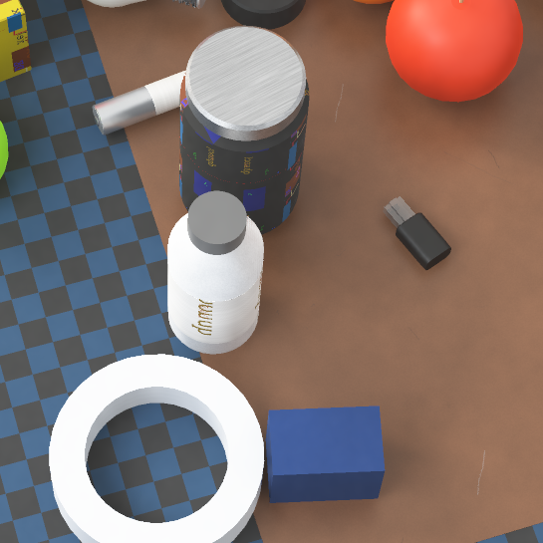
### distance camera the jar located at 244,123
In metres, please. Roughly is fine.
1.16 m

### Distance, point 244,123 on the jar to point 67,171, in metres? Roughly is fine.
0.17 m

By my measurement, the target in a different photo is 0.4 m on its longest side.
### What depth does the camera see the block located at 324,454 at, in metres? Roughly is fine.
1.18 m

